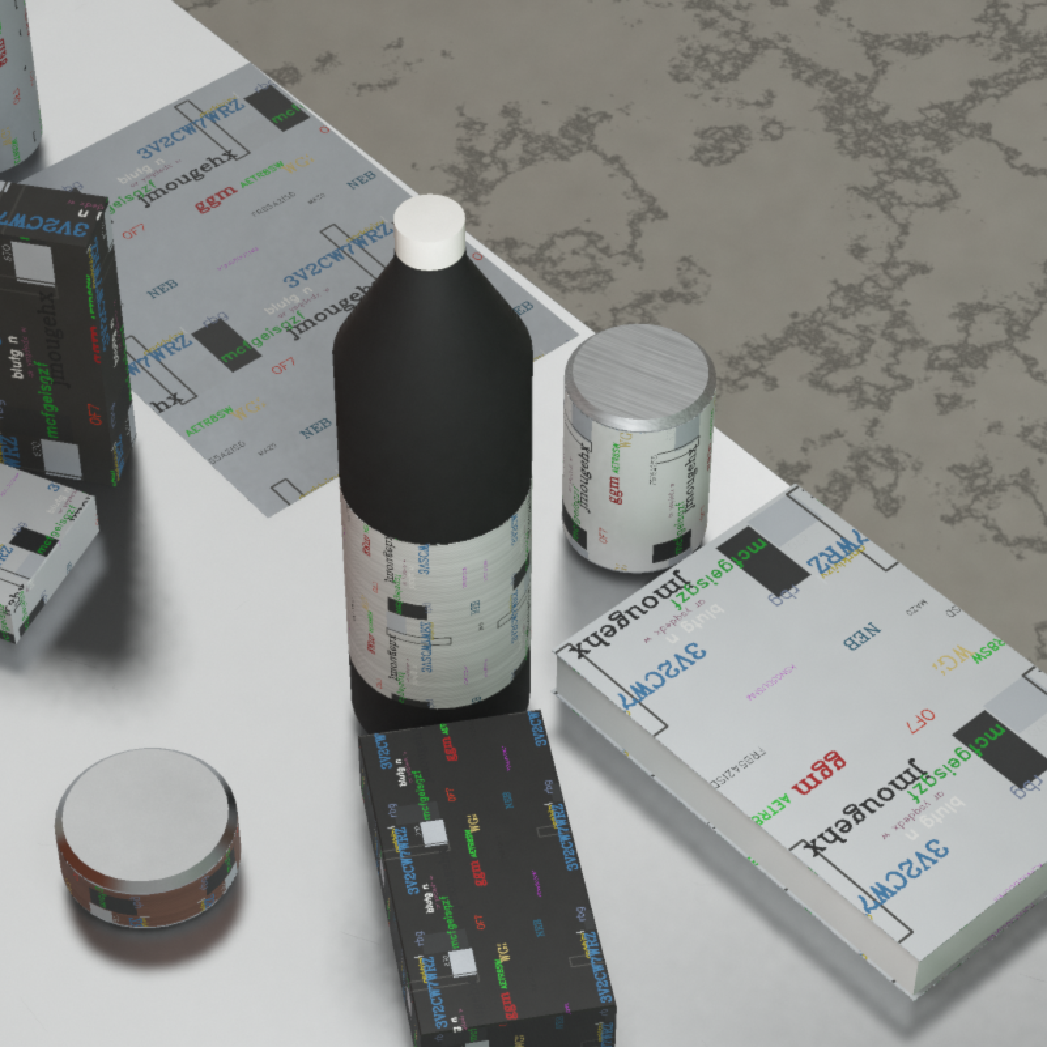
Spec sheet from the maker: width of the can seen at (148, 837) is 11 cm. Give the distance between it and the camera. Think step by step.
Actual size = 11.0 cm, as given
Edges: (58, 849), (238, 826)
Apparent size = √((238 − 58)² + (849 − 826)²) = 181 px
Focal length ≈ 3360 px
Distance = focal length × actual size ÷ apparent size = 3360 × 11.0 ÷ 181 = 204.2 cm
